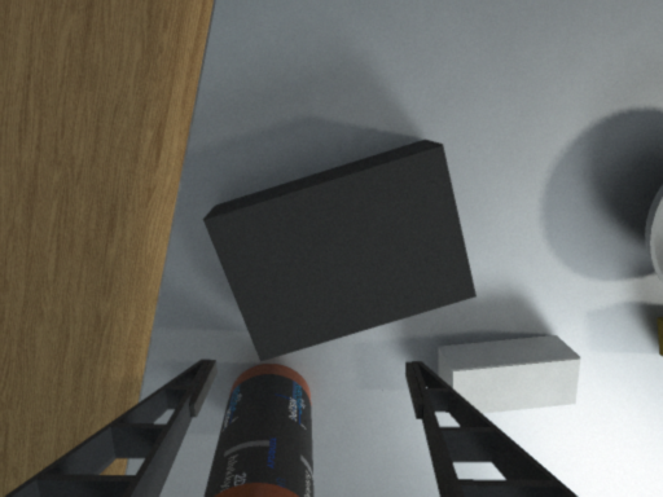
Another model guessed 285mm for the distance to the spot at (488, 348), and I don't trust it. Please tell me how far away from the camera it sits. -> 352mm
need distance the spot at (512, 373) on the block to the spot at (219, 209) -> 239mm
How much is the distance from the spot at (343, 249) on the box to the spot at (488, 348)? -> 153mm
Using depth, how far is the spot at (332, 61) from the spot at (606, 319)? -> 292mm
